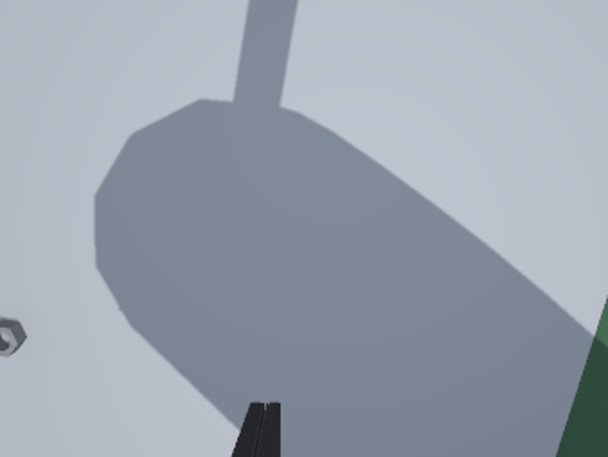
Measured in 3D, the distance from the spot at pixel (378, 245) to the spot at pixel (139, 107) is 111 mm.
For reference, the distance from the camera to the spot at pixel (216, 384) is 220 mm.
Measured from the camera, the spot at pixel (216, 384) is 220 mm away.
